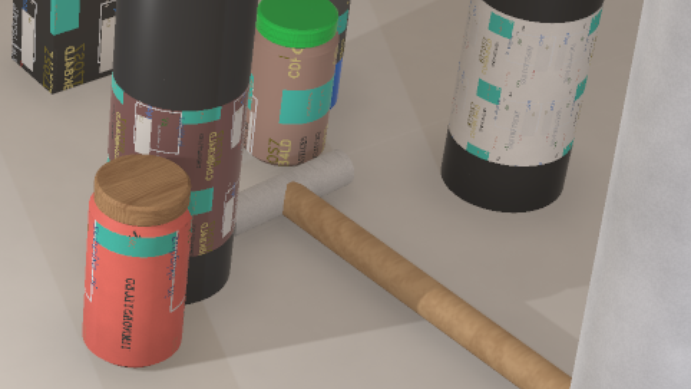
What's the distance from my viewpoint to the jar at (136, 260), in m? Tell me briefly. Roughly 1.41 m.
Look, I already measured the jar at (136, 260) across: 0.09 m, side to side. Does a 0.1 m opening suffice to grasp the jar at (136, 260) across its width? yes
